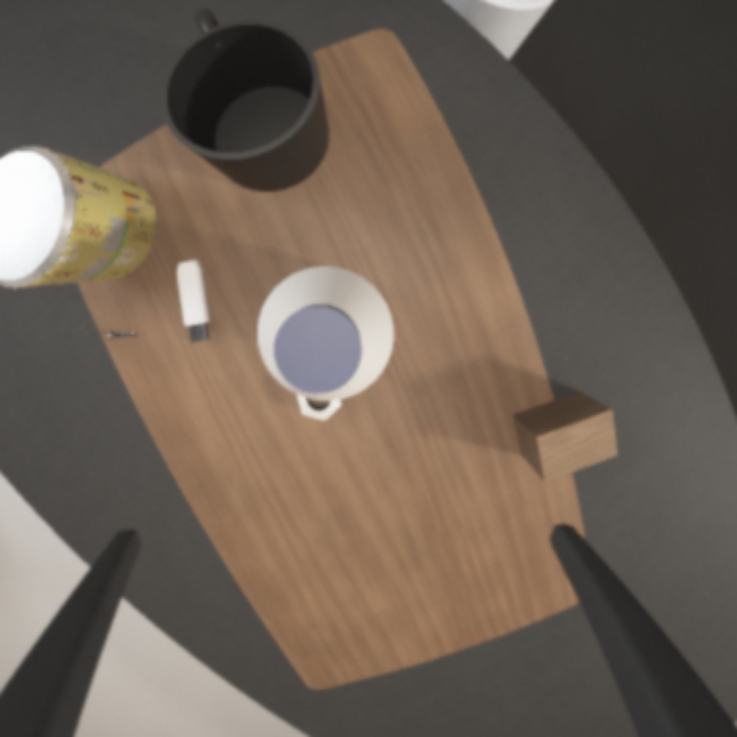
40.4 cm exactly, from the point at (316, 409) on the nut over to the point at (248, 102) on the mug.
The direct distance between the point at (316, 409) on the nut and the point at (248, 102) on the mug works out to 40.4 cm.
